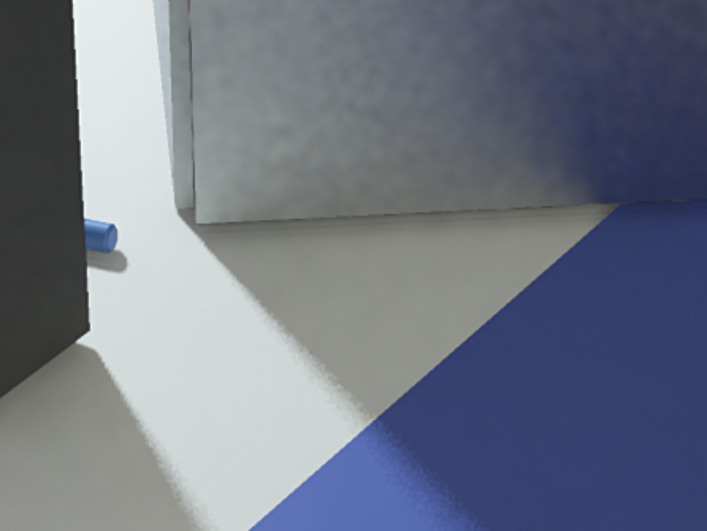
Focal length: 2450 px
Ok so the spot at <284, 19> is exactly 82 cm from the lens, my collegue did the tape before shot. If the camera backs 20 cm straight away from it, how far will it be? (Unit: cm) 102 cm
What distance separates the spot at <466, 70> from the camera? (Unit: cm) ~83.8 cm
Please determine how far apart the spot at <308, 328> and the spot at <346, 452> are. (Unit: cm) ~7.3 cm
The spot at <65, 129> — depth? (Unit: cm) ~75.3 cm
